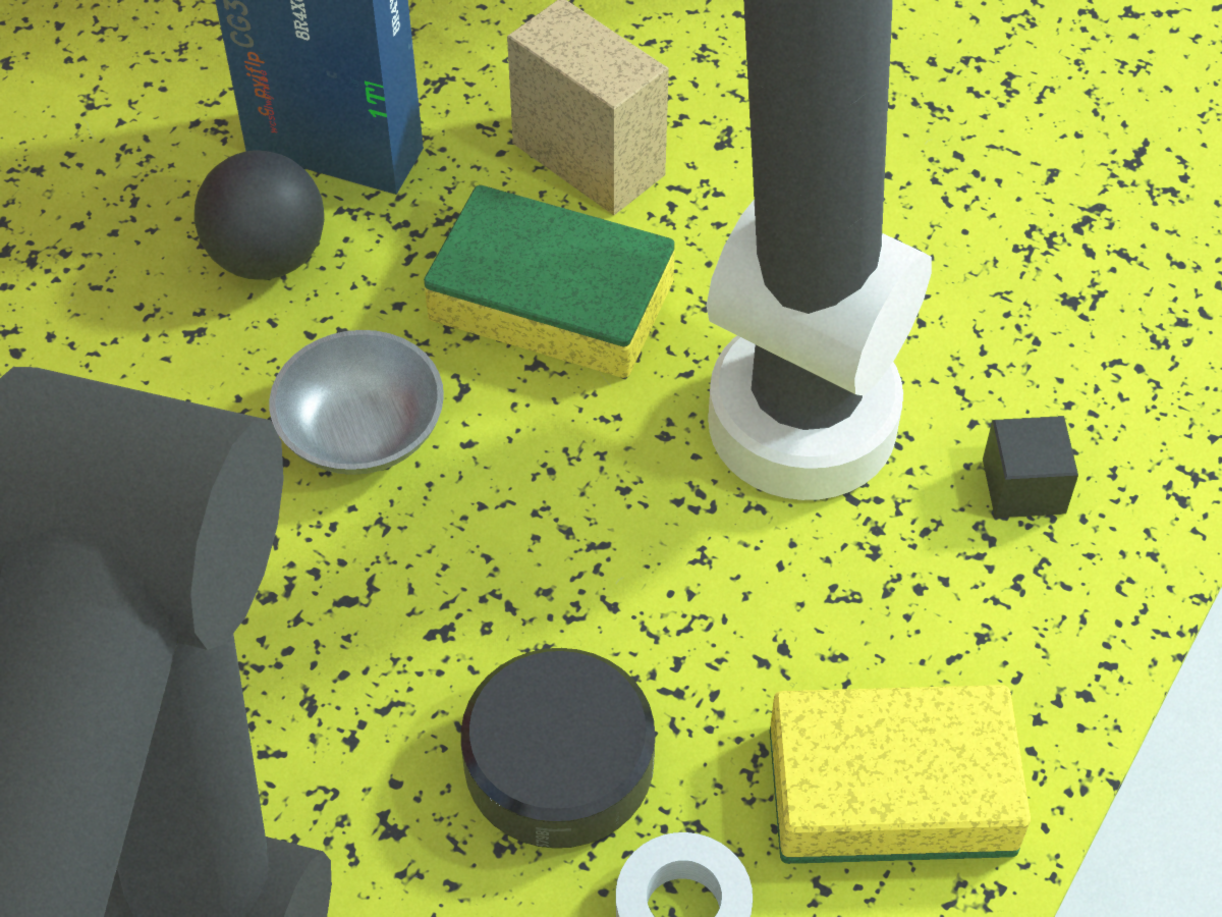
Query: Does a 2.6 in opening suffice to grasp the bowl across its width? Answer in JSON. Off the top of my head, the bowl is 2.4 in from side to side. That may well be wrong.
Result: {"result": false}
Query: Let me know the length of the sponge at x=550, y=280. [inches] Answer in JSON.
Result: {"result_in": 4.6}
